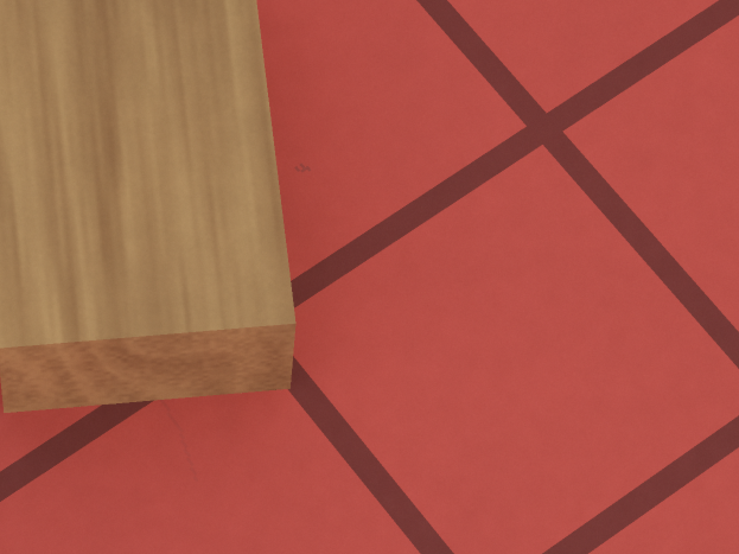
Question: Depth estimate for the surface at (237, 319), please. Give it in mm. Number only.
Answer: 430

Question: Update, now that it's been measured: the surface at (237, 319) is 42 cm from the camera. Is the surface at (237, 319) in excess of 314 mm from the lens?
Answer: Yes

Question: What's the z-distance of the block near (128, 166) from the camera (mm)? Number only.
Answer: 429

